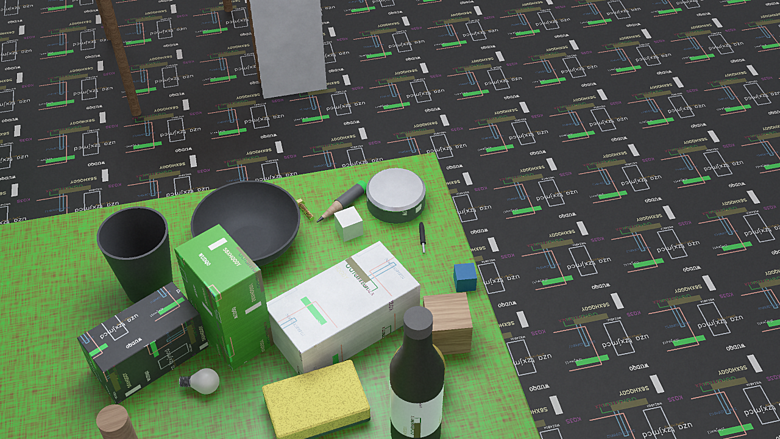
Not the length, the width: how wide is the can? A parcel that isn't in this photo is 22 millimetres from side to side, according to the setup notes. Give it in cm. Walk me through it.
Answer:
Depth ≈ 135.7 cm
Endpoints: (366, 196), (425, 196)
Size in pixels = 425 - 366 = 59 px
Focal length ≈ 960 px
Actual size = depth × size in pixels / focal length = 135.7 × 59 / 960 = 8.3 cm
